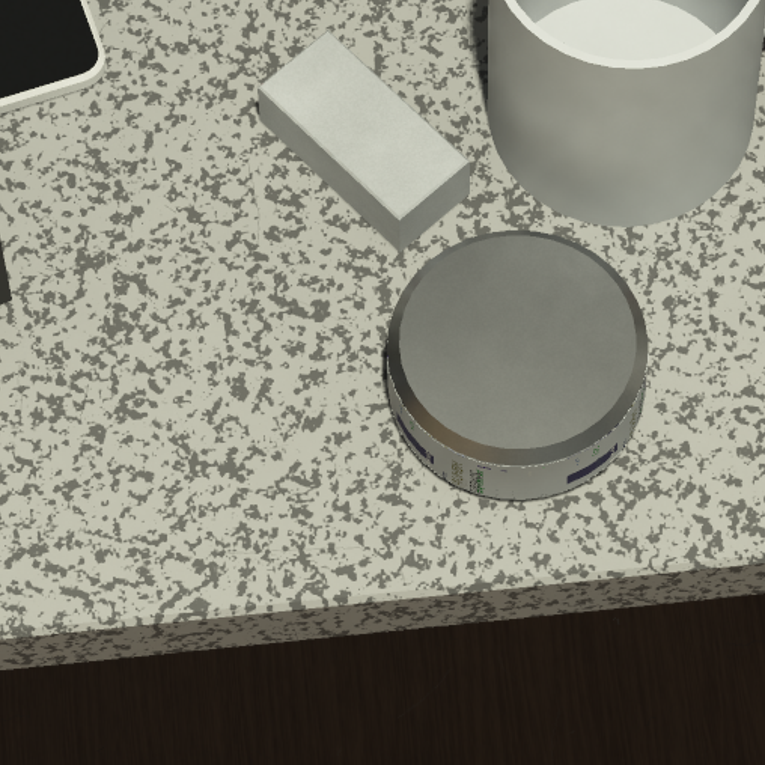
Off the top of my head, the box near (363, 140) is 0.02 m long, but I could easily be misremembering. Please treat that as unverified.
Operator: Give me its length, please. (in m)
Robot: 0.07 m
